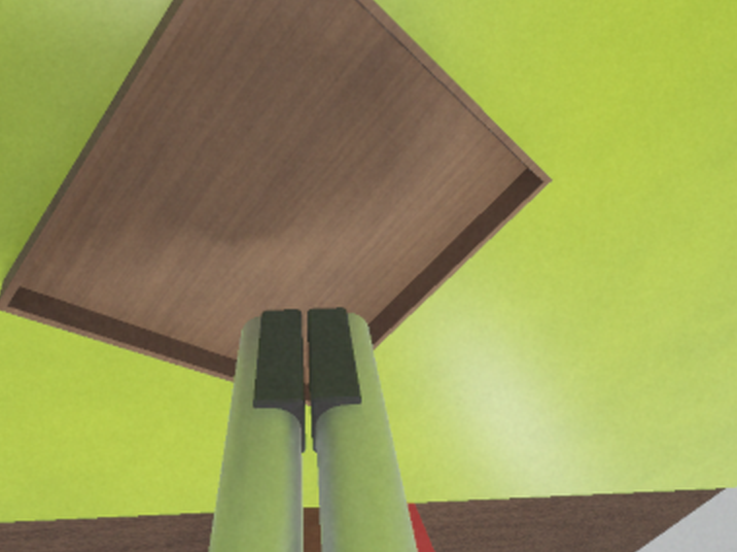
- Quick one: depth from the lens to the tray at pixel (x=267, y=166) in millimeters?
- 142mm
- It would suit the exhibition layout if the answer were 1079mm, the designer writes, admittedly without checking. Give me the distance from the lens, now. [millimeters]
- 142mm
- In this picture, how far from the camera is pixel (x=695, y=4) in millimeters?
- 161mm
